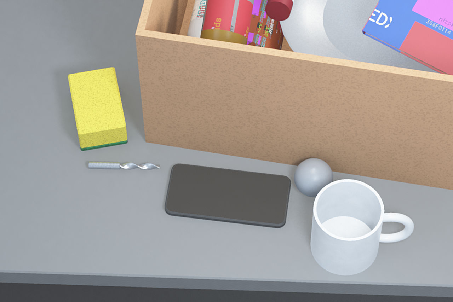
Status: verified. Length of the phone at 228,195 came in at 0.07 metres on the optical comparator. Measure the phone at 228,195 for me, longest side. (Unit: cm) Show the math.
Real span ≈ 7.0 cm (as stated)
There's nothing to calculate: the length is 7.0 cm.
